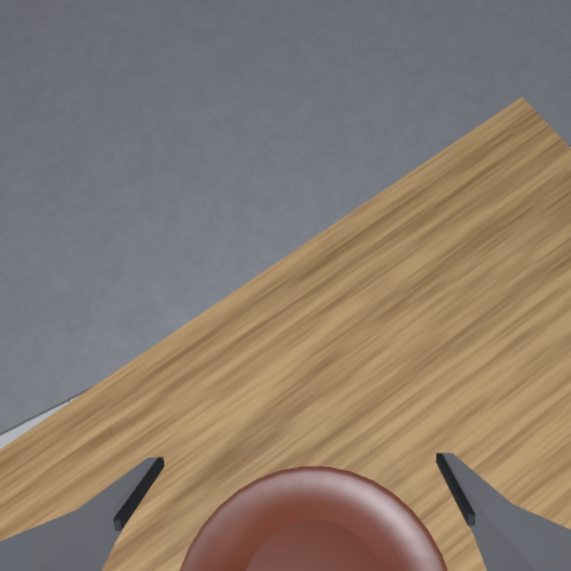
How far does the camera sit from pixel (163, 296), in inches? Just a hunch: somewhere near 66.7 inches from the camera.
48.1
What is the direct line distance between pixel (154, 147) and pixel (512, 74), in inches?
51.6
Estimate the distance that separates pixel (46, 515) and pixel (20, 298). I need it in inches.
50.2
